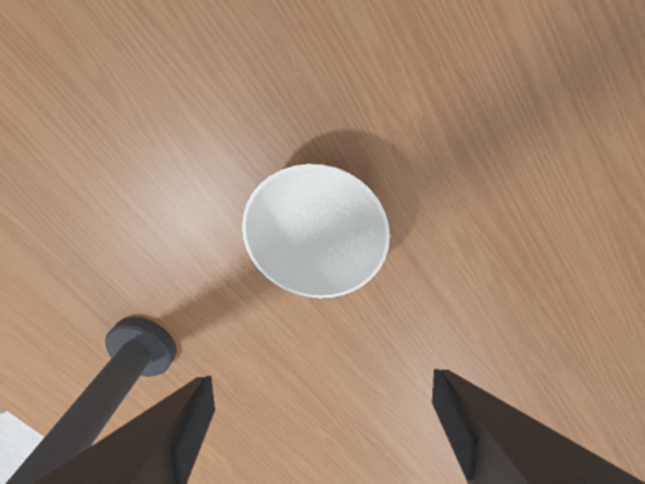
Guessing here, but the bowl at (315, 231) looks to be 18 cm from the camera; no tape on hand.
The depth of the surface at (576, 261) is 35.8 cm.
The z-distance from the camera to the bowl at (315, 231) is 37.5 cm.
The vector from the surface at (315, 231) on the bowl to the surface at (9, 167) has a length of 33.8 cm.
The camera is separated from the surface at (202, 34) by 30.6 cm.
